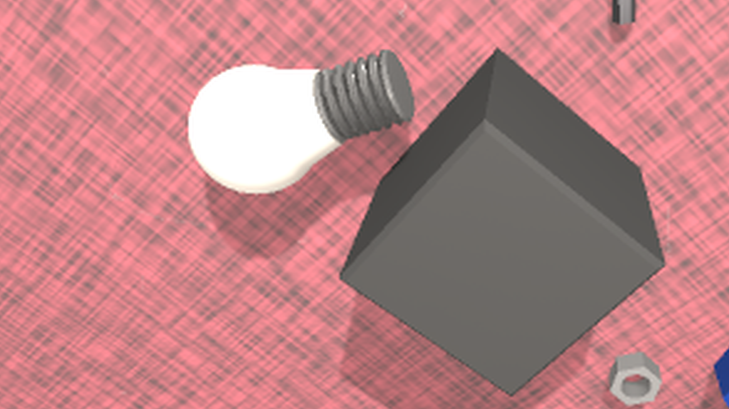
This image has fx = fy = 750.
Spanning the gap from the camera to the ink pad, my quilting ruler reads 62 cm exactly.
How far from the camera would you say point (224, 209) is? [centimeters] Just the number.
21
